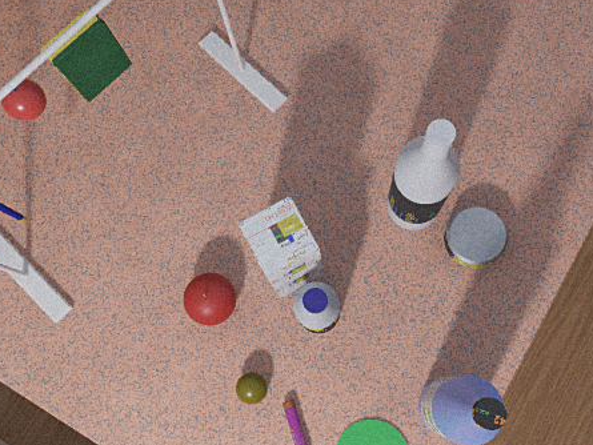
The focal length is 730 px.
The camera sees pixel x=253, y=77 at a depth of 1086 millimeters.
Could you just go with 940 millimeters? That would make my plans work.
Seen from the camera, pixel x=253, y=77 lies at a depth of 1086 millimeters.
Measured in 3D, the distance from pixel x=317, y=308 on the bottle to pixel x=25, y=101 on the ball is 388 millimeters.
